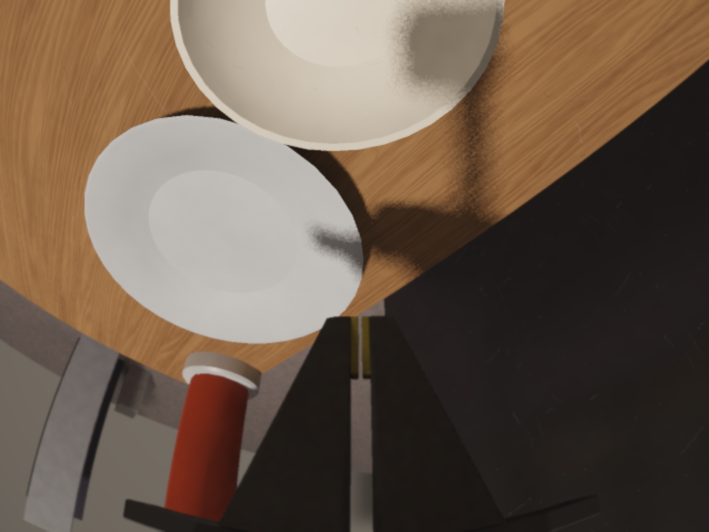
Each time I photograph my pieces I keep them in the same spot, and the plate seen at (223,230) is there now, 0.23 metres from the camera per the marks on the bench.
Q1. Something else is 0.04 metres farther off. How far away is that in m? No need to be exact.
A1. 0.27 metres

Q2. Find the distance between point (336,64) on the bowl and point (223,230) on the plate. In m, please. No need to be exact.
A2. 0.14 metres

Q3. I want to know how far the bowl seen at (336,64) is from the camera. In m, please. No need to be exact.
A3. 0.15 metres

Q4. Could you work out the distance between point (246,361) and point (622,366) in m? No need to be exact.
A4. 0.6 metres

